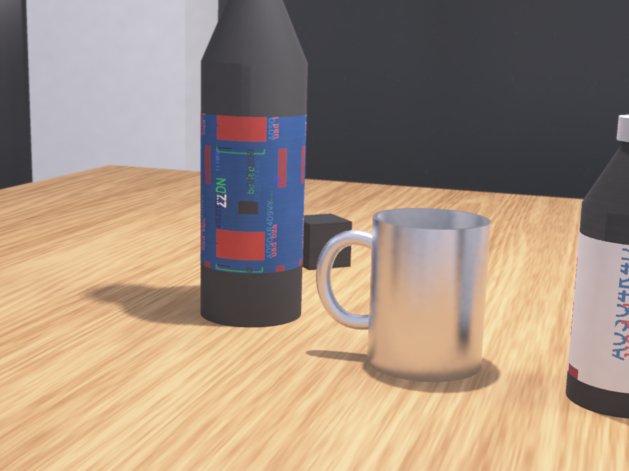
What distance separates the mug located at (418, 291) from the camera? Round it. 56cm from the camera.
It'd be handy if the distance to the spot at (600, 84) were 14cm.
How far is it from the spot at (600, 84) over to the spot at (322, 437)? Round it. Straight line: 398cm.
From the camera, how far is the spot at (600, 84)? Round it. It's roughly 418cm from the lens.
